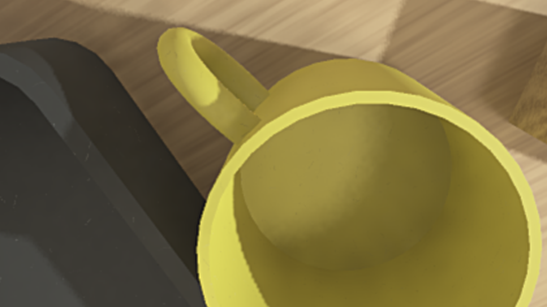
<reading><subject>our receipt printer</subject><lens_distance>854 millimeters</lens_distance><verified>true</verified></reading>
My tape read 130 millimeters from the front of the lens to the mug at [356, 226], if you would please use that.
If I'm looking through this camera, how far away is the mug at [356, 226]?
130 millimeters
